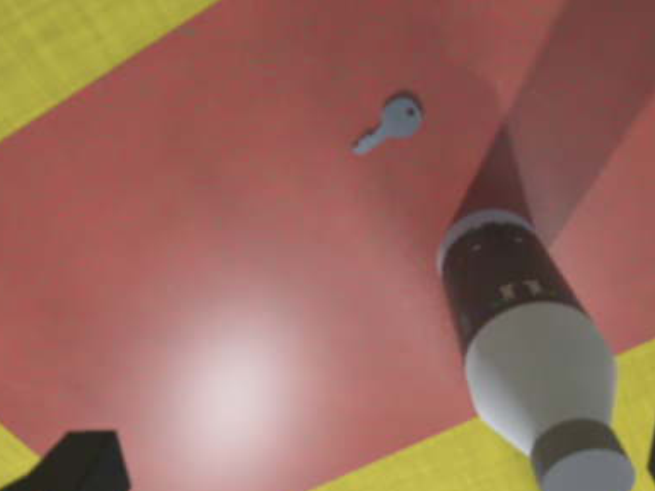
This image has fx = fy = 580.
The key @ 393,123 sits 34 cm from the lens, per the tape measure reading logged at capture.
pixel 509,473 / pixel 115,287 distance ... 34.5 cm
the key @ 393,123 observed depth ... 34 cm
